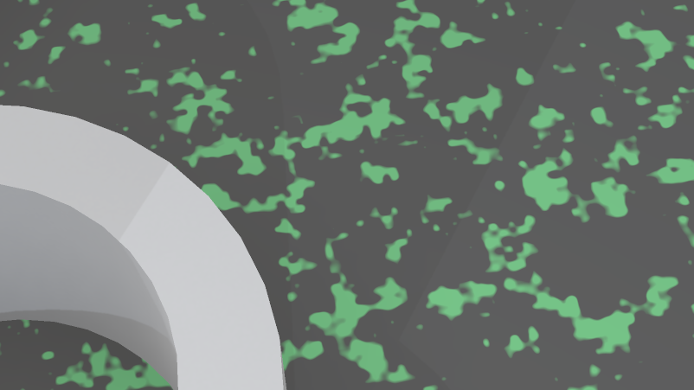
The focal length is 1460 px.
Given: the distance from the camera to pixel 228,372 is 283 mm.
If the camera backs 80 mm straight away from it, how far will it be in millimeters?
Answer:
363 mm.
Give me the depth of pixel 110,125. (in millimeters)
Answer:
394 mm.
